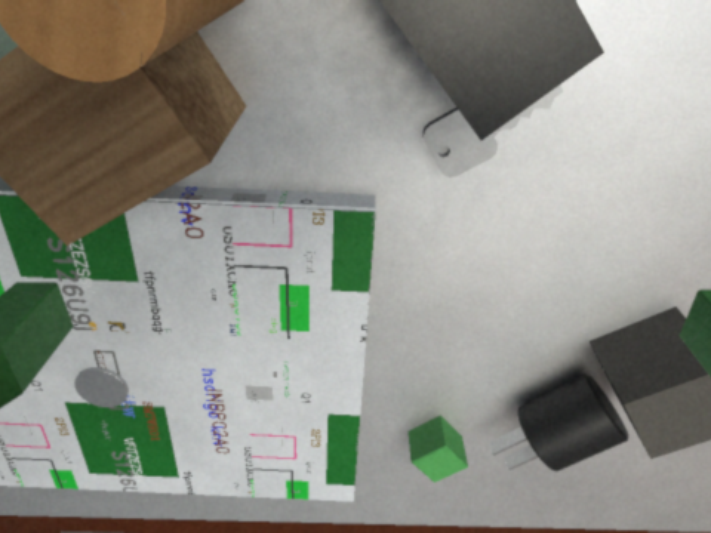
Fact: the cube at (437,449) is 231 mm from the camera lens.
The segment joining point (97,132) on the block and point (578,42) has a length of 115 mm.
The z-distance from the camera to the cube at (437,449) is 231 mm.
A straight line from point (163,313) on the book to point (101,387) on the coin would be 50 mm long.
